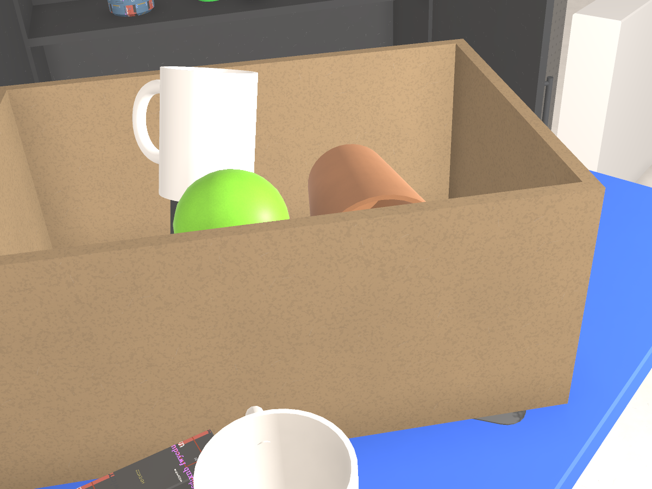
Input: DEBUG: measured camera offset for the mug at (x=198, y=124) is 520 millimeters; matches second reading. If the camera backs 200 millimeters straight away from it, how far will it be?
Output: Going by the figure you gave, it's 720 millimeters.
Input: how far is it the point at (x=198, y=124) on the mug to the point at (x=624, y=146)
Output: It comes to 2078 millimeters.
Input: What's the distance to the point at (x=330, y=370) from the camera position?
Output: That's 481 millimeters.
